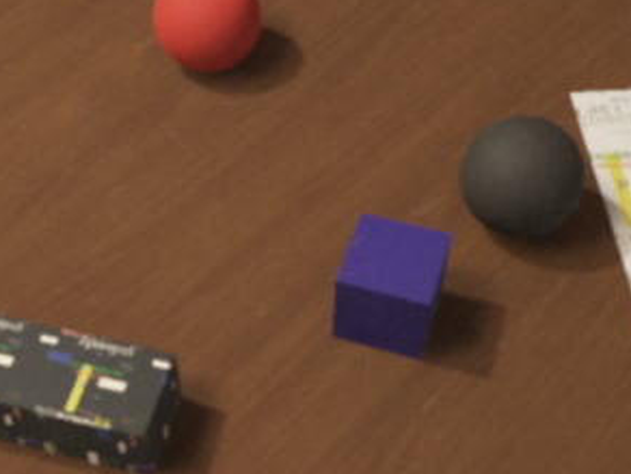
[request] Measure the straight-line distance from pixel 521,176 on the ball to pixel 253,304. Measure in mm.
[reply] 157 mm.
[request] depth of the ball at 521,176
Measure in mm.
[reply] 611 mm.
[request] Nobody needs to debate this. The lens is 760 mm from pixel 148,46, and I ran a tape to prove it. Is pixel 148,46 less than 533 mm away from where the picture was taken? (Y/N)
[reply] N.
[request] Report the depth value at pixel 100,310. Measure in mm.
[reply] 617 mm.
